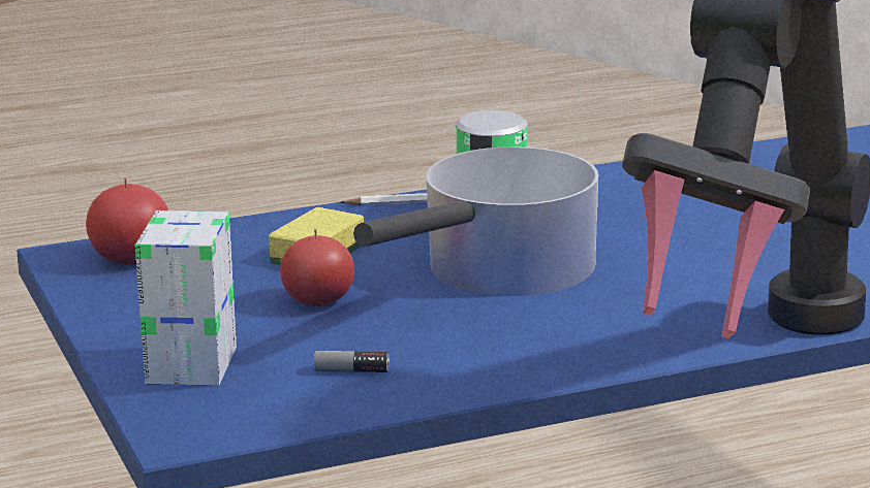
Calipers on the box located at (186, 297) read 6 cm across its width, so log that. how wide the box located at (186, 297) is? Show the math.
True span = 6.0 cm (your figure)
Answer: 6.0 cm
